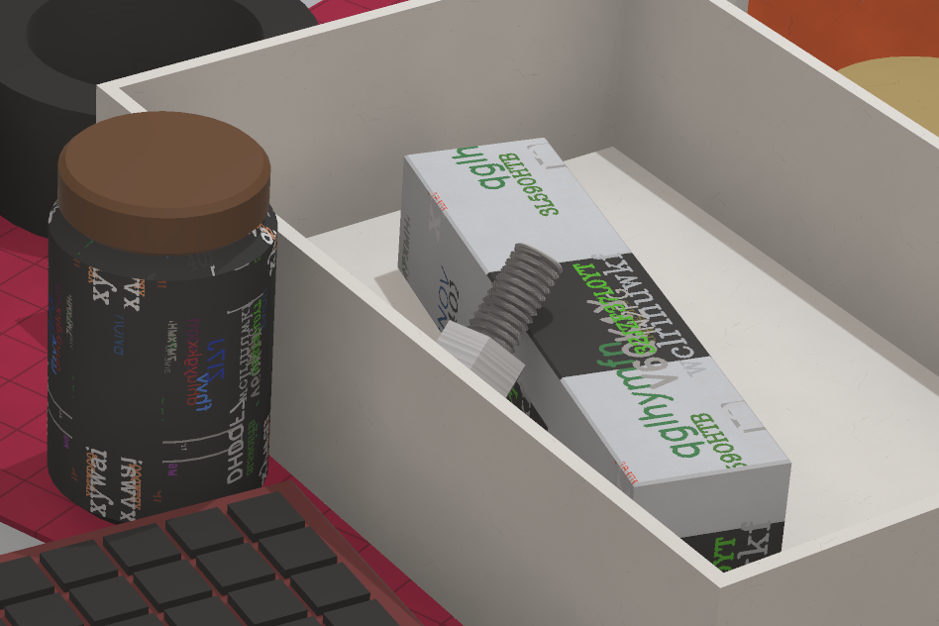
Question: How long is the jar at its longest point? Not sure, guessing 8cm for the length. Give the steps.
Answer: Depth ≈ 115.5 cm
Edges: (157, 513), (165, 111)
Apparent size = √((165 − 157)² + (513 − 111)²) = 402 px
Focal length ≈ 4150 px
Physical size = depth × apparent size / focal length = 115.5 × 402 / 4150 = 11.2 cm
